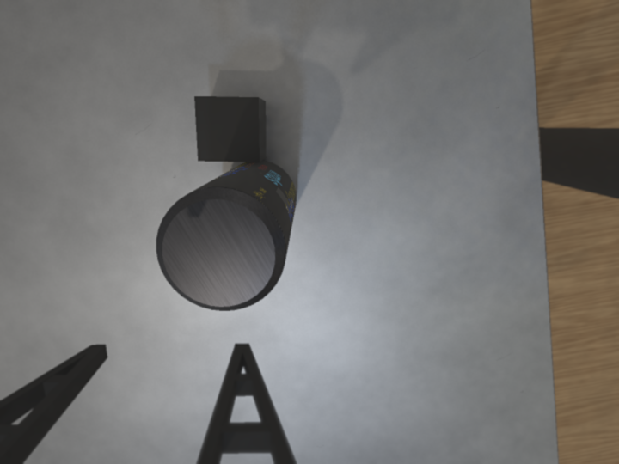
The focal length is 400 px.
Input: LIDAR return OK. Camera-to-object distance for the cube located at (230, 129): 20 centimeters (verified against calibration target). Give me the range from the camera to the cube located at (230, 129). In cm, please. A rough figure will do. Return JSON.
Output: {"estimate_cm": 20}
